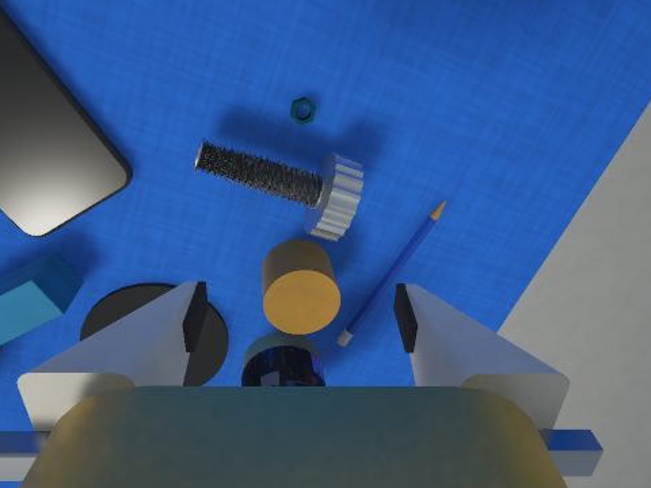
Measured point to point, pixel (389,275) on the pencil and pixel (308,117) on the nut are 12 cm apart.
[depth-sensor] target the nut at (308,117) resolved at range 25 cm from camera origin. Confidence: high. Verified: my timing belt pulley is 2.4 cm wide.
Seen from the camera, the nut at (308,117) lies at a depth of 25 cm.
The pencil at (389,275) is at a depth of 31 cm.
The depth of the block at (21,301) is 25 cm.
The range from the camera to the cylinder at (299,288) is 26 cm.
